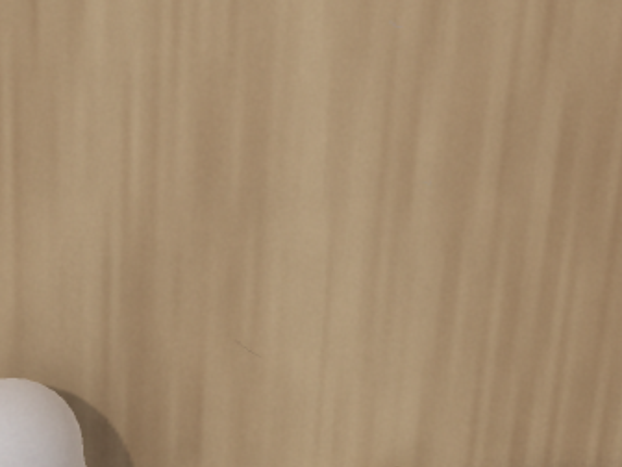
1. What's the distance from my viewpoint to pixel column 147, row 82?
156 mm
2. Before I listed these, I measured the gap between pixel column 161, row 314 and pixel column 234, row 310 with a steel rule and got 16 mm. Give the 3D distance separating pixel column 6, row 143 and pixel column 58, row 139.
11 mm
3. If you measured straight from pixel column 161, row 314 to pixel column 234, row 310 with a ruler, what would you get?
16 mm
